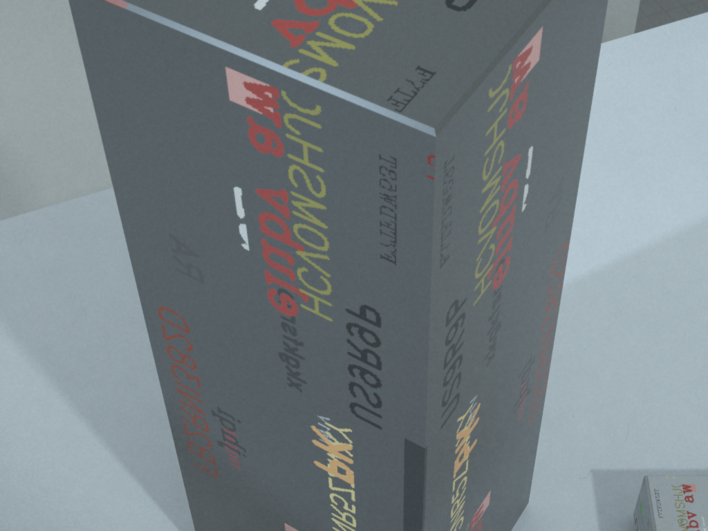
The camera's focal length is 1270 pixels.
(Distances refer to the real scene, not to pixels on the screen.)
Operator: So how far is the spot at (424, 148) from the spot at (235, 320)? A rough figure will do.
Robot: 9 cm.
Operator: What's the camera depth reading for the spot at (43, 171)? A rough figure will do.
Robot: 87 cm.
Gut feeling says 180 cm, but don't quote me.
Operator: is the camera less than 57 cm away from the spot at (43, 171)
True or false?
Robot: False.
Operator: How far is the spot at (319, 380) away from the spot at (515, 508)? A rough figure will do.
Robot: 13 cm.
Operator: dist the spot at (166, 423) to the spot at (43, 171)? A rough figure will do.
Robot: 49 cm.
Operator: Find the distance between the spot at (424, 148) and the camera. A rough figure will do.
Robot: 20 cm.
